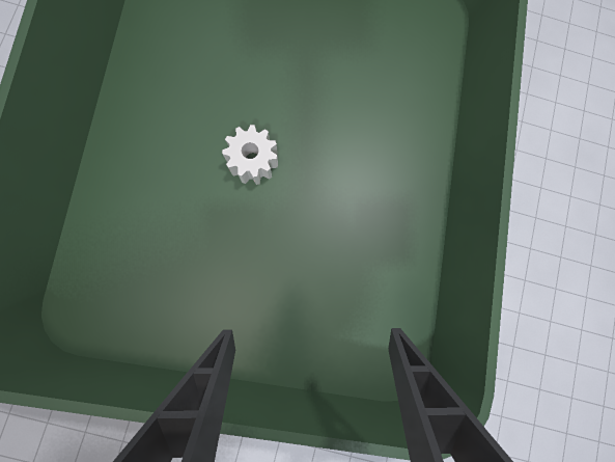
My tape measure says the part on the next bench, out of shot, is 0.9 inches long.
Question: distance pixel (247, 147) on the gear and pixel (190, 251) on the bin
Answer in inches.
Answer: The vector from pixel (247, 147) on the gear to pixel (190, 251) on the bin has a length of 3 inches.

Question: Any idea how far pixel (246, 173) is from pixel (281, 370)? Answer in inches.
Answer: Measured point to point, pixel (246, 173) and pixel (281, 370) are 5 inches apart.

